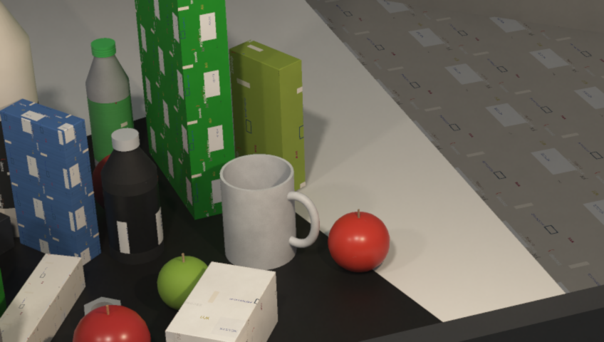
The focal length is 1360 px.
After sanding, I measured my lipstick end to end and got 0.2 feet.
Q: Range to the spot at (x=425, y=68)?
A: Somewhere near 12.9 feet.
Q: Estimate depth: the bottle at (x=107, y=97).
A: Looks like 5.5 feet.
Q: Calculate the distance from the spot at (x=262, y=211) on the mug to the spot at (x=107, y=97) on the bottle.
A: Just about 1 foot.
